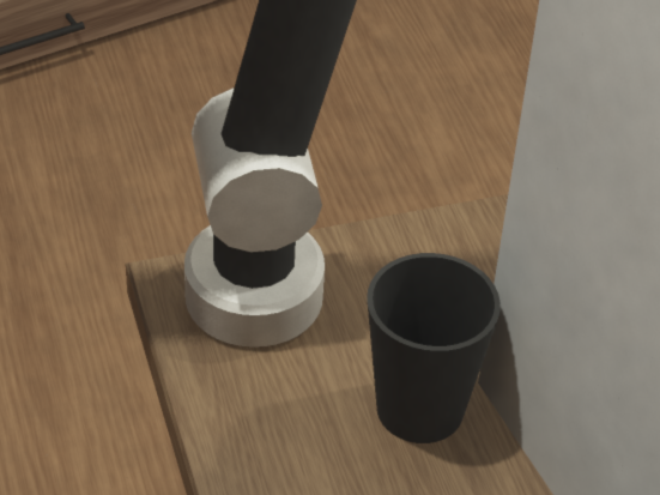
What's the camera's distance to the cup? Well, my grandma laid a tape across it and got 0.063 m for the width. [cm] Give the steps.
True size = 6.3 cm (given)
Edge pixels: (368, 327), (480, 366)
Size in the image = sqrt((480 - 368)^2 + (366 - 327)^2) = 119 px
Focal length: about 1700 px
Depth = focal length * true size / size in the image = 1700 * 6.3 / 119 = 90.0 cm
